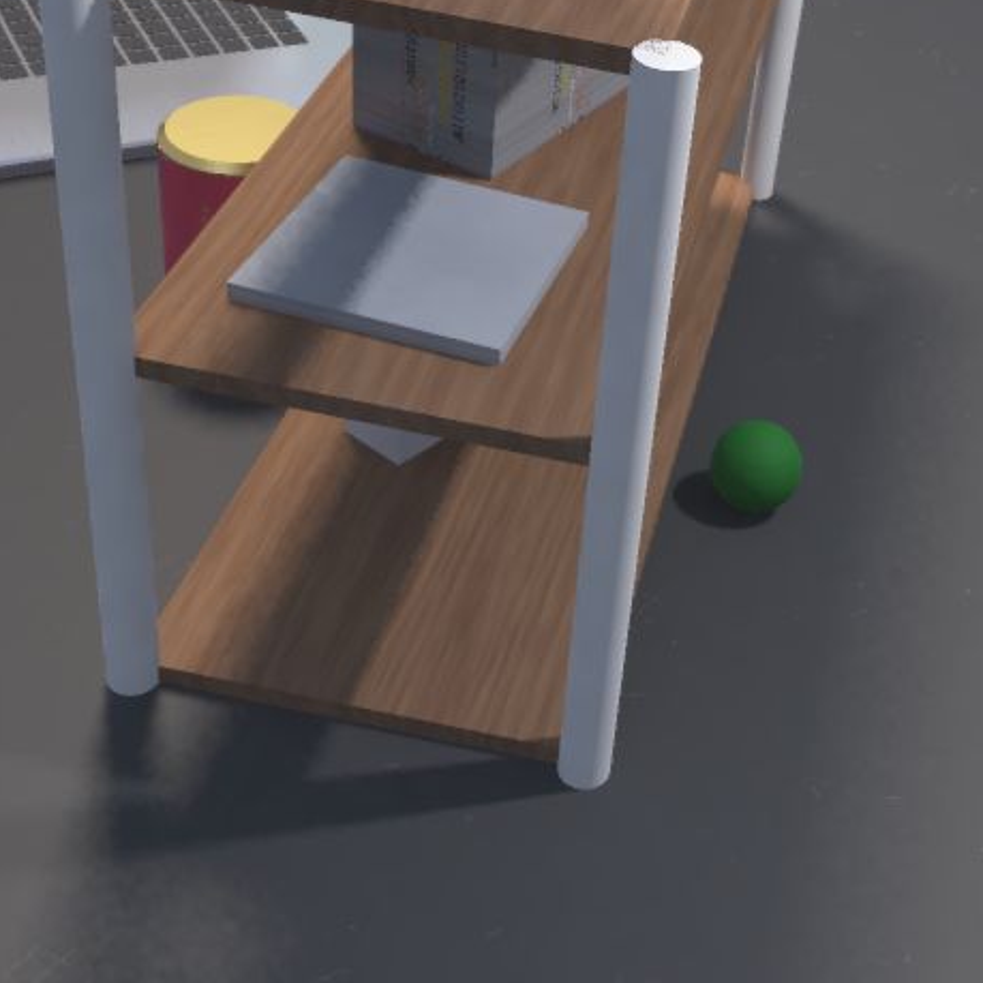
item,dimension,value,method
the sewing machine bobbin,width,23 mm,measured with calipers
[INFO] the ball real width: 41 mm.
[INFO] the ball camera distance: 807 mm.
